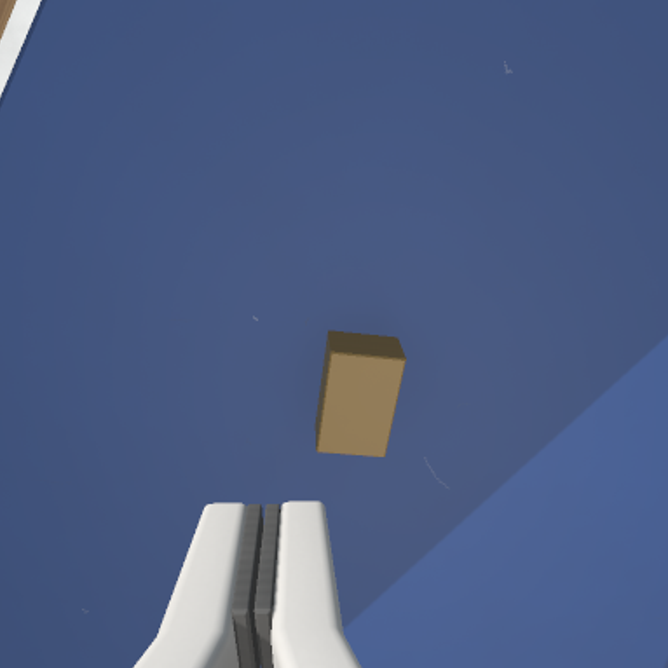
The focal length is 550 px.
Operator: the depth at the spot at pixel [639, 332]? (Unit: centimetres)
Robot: 22.9
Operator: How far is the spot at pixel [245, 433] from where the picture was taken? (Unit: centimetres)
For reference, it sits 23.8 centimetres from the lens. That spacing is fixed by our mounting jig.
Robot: 23.8
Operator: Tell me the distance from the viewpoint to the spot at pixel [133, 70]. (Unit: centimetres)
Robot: 18.4
